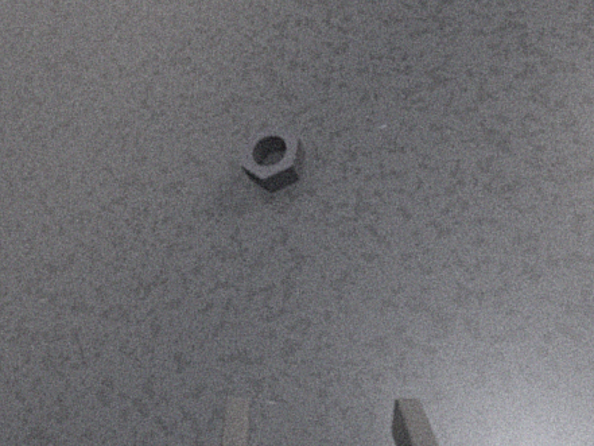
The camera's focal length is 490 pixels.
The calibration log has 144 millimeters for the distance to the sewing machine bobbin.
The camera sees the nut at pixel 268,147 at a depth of 355 millimeters.
